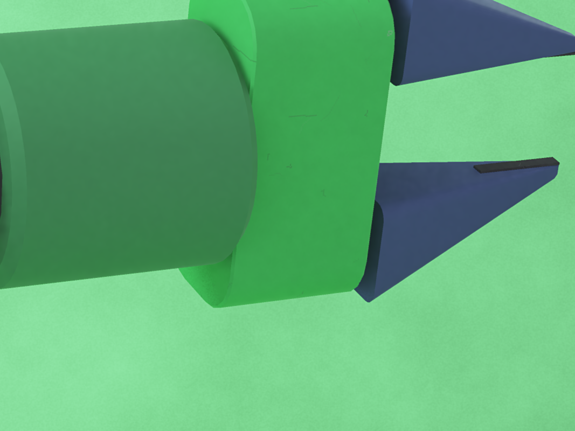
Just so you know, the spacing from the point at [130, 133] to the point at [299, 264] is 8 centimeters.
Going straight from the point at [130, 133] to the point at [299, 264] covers 8 centimeters.
